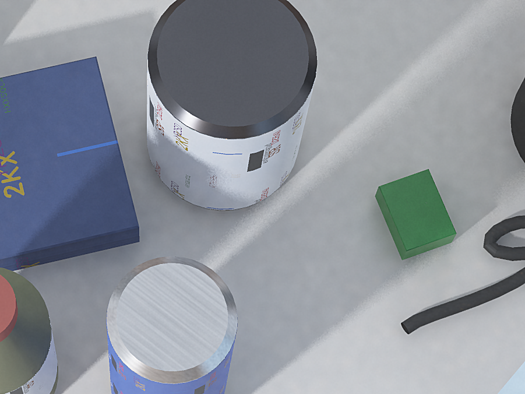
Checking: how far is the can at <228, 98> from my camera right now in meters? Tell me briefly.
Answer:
About 0.822 m.
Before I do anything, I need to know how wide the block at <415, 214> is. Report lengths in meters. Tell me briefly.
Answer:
0.028 m
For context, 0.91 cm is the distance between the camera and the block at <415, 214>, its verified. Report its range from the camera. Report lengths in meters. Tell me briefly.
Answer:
I think there's been a mix-up: it looks like 0.906 m, not 0.91 cm.
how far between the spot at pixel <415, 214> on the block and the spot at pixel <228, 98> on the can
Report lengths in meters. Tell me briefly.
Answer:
~0.134 m
